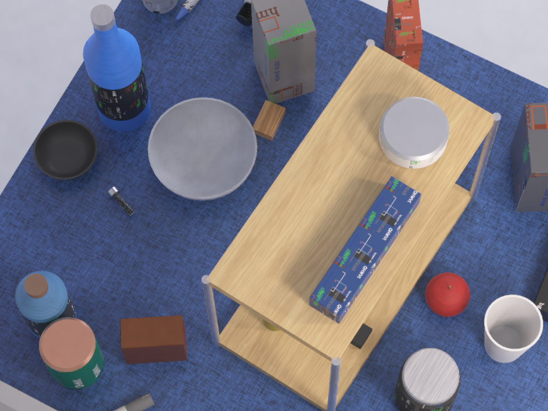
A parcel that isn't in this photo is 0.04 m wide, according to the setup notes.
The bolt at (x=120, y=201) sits 2.34 m from the camera.
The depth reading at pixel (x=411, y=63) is 2.3 m.
